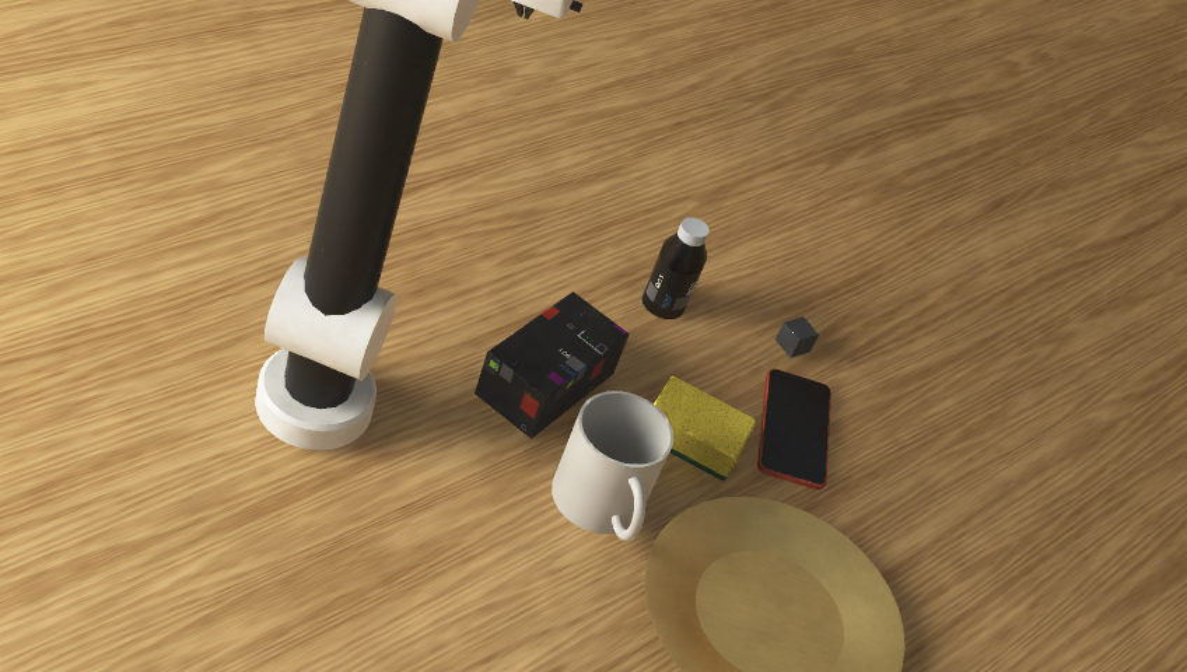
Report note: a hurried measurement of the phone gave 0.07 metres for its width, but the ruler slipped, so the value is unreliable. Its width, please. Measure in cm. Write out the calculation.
Depth ≈ 150.2 cm
Opposite edges: (762, 425), (828, 432)
Size in pixels = √((828 − 762)² + (432 − 425)²) = 66 px
Focal length ≈ 1470 px
Actual size = depth × size in pixels / focal length = 150.2 × 66 / 1470 = 6.7 cm
